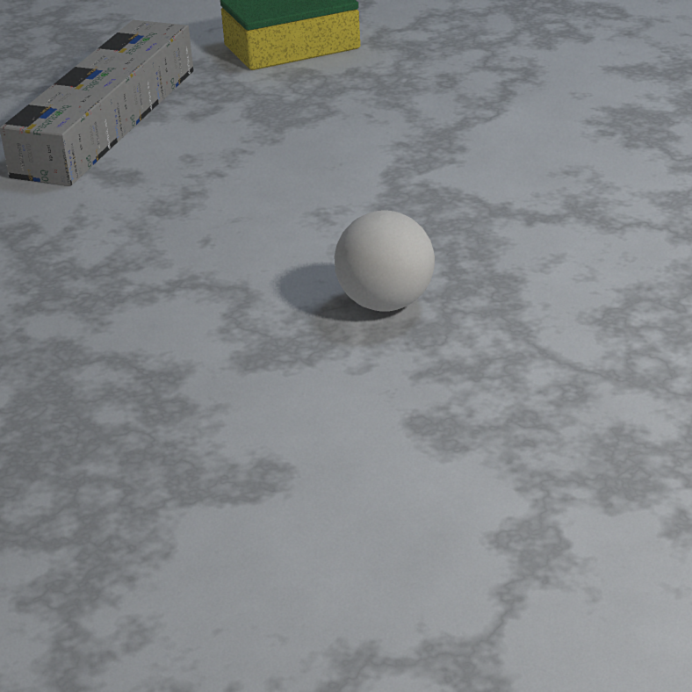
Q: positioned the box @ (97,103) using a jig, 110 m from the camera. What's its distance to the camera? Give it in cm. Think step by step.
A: 110 m can't be right, so I'll go by the picture.
True span ≈ 6.1 cm
Edges: (72, 68), (125, 134)
Span in pixels = √((125 − 72)² + (134 − 68)²) = 85 px
Focal length ≈ 1510 px
Depth = focal length × true span / span in pixels = 1510 × 6.1 / 85 = 108.4 cm
